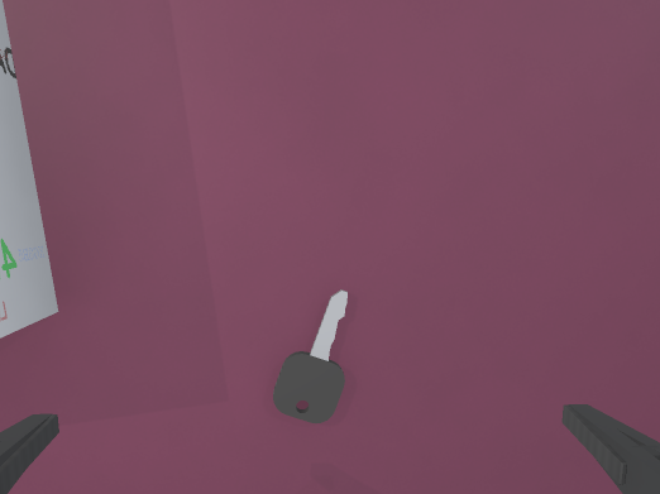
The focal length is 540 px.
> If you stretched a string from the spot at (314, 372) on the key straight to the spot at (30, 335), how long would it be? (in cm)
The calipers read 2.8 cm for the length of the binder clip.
8.2 cm or so.
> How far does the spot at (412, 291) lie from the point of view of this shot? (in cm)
16.4 cm from the camera.
